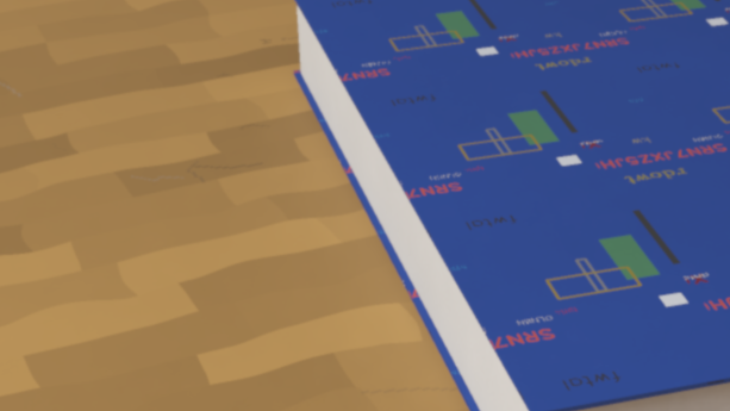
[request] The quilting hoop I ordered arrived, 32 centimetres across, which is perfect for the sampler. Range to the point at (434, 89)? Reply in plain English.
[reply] Depth: 41.3 centimetres.
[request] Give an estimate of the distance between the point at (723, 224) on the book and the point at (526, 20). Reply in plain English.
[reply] That's roughly 10.5 centimetres.
